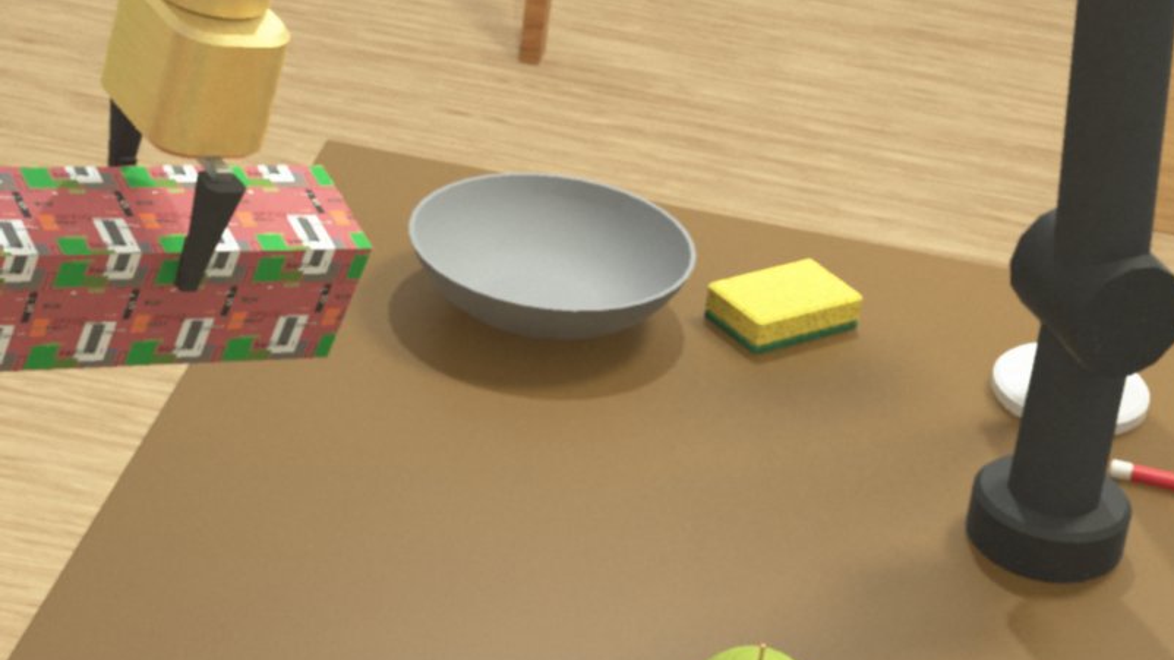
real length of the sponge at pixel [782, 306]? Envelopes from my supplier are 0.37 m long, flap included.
Looks like 0.09 m.
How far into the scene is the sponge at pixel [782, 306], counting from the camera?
Looks like 2.06 m.
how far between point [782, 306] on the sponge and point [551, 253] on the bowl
0.16 m
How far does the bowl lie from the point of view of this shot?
It's roughly 2.11 m from the lens.
